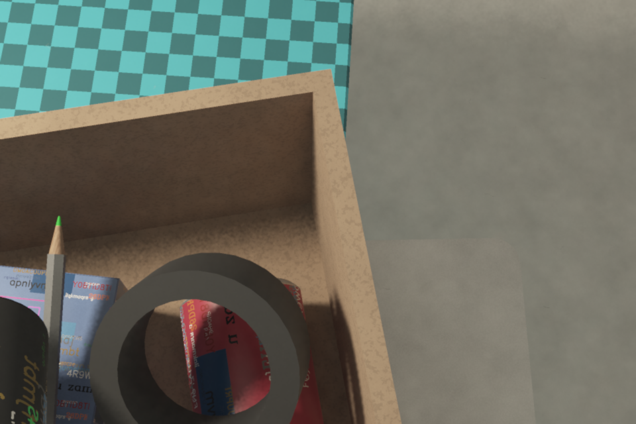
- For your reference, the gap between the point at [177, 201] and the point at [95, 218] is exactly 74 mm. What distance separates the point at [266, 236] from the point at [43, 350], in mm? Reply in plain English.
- 275 millimeters
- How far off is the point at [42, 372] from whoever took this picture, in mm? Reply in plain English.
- 617 millimeters.
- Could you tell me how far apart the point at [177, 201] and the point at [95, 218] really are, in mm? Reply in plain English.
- I'll go with the given 74 millimeters.
